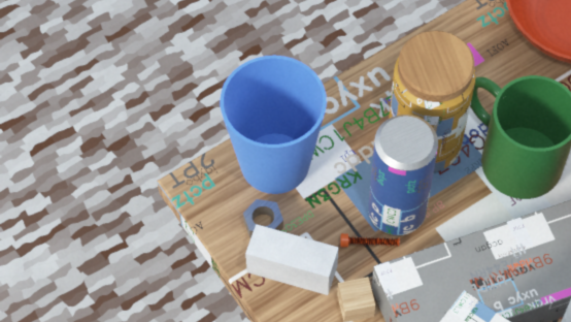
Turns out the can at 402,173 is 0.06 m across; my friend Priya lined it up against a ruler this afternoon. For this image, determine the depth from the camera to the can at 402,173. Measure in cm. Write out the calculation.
Actual size ≈ 6.0 cm (given)
Opposite edges: (372, 171), (432, 177)
Size in the image = √((432 − 372)² + (177 − 171)²) = 60 px
Focal length ≈ 1460 px
Depth = focal length × actual size ÷ size in the image = 1460 × 6.0 ÷ 60 = 146.0 cm
